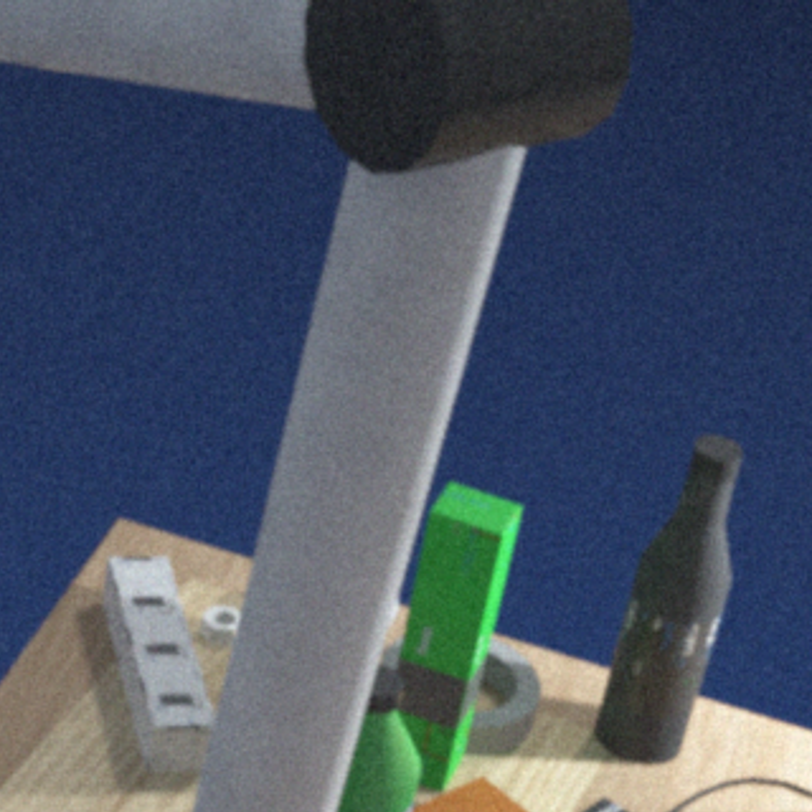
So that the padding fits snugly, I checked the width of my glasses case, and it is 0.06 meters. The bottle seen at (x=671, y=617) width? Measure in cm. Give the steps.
Depth ≈ 183.7 cm
Edge pixels: (634, 587), (719, 611)
Span in the image = √((719 - 634)² + (611 - 587)²) = 88 px
Focal length ≈ 2870 px
Physical span = depth · span in the image / focal length = 183.7 · 88 / 2870 = 5.6 cm
